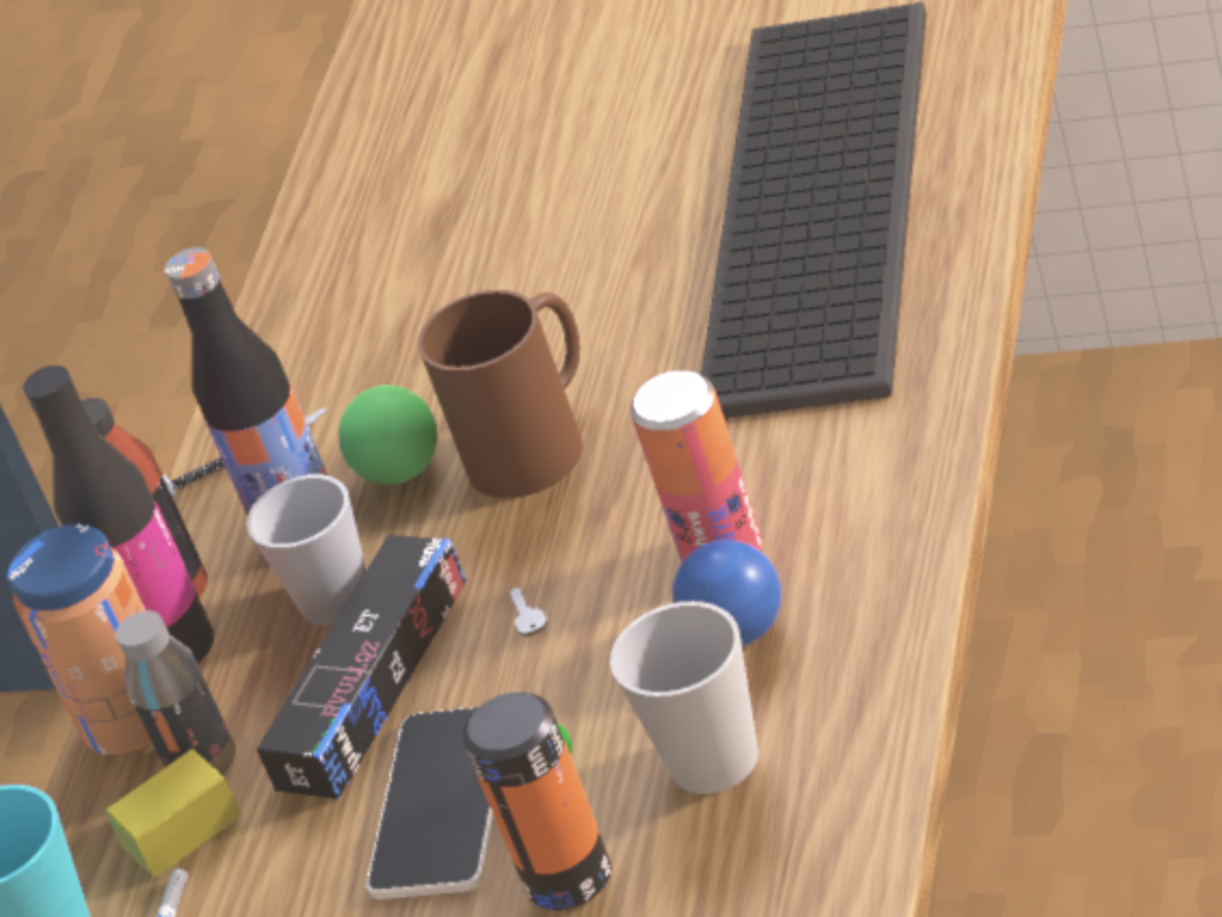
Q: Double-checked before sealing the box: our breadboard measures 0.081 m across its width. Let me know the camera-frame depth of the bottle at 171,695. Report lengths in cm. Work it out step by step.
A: Physical size ≈ 4.4 cm
Opposite edges: (139, 712), (204, 681)
Size in the image = √((204 - 139)² + (712 - 681)²) = 72 px
Focal length ≈ 3690 px
Distance from the camera = focal length · physical size / size in the image = 3690 · 4.4 / 72 = 225.5 cm
